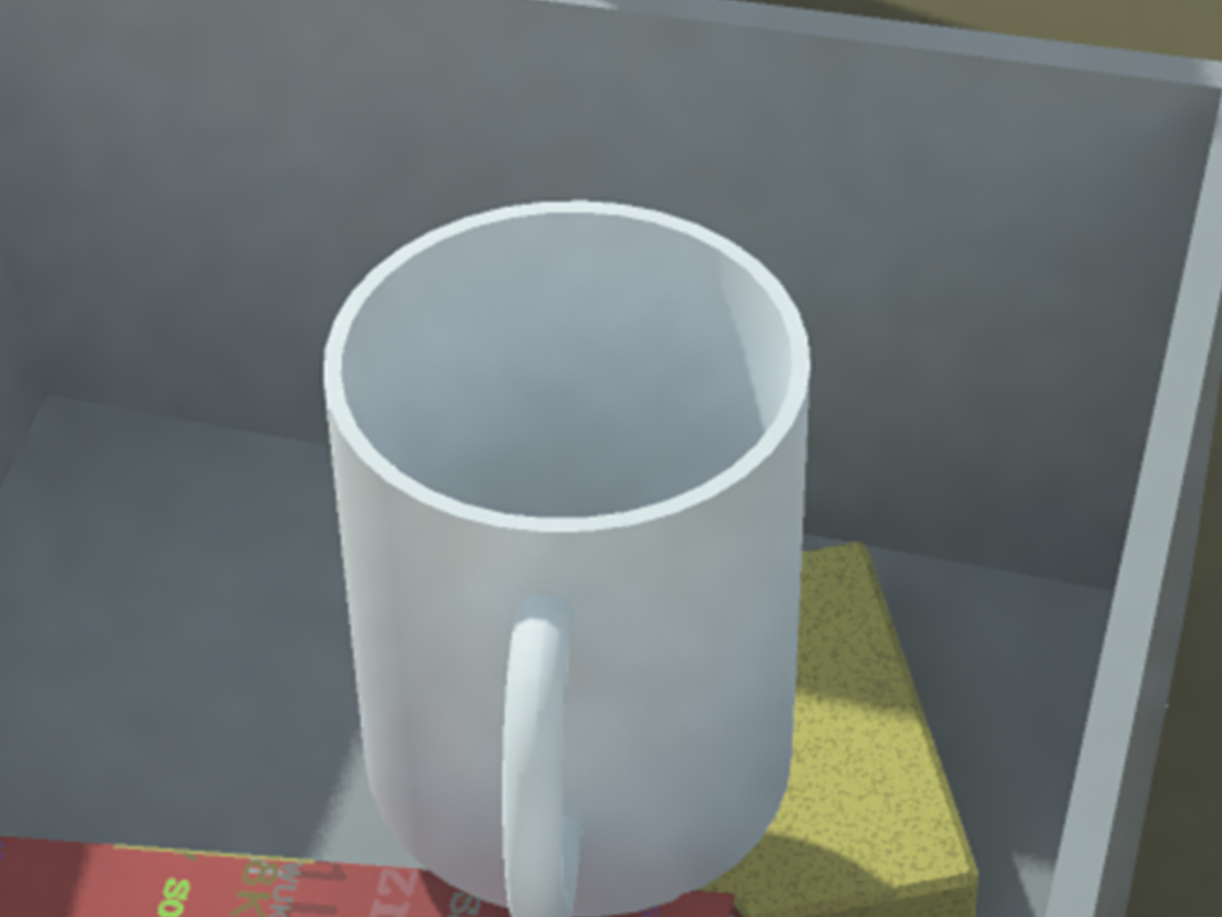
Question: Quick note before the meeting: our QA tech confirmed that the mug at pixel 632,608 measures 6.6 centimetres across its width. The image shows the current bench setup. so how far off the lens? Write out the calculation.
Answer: Physical size ≈ 6.6 cm (your figure)
Edges: (347, 593), (800, 544)
Size in the image = √((800 − 347)² + (593 − 544)²) = 456 px
Focal length ≈ 2980 px
Distance from the camera = focal length × physical size ÷ size in the image = 2980 × 6.6 ÷ 456 = 43.1 cm
